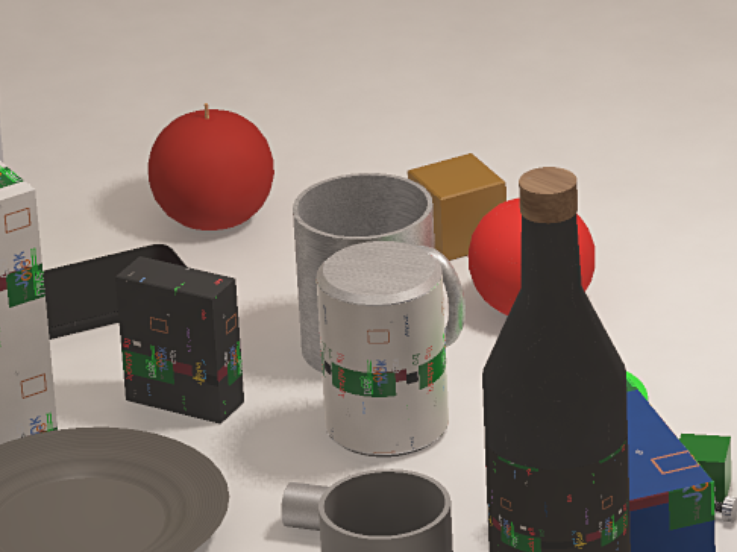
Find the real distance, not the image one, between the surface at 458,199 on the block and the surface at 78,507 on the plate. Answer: I get 1.2 ft.
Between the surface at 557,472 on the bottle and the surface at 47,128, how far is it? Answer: Roughly 2.6 ft in a straight line.
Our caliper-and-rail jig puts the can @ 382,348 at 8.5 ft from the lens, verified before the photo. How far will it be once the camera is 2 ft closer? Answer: That comes to 6.5 ft.
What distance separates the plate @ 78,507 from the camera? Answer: 8.5 ft.
